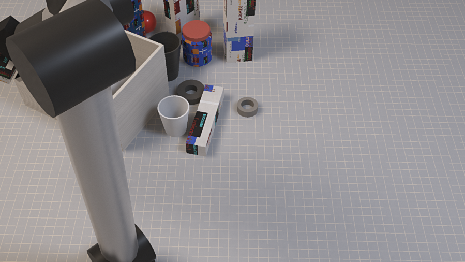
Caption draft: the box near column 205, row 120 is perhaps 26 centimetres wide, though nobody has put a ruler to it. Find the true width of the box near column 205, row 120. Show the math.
Distance ≈ 121.5 cm
Edges: (194, 117), (216, 123)
Size in the image = √((216 - 194)² + (123 - 117)²) = 23 px
Focal length ≈ 520 px
Physical size = distance × size in the image / focal length = 121.5 × 23 / 520 = 5.4 cm
